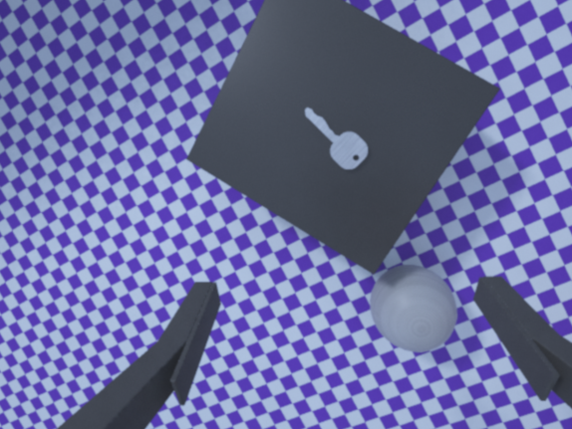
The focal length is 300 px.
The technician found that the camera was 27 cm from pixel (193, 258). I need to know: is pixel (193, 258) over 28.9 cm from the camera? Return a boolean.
false
